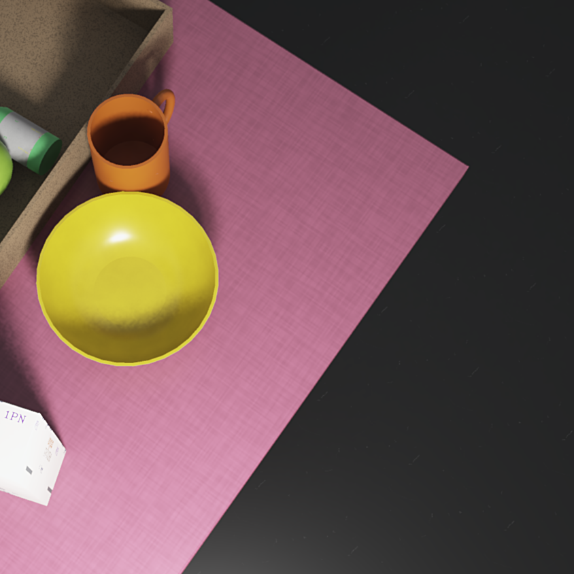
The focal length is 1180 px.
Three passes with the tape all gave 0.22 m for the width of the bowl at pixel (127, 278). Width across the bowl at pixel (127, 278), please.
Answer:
0.22 m
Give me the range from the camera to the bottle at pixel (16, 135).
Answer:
1.5 m
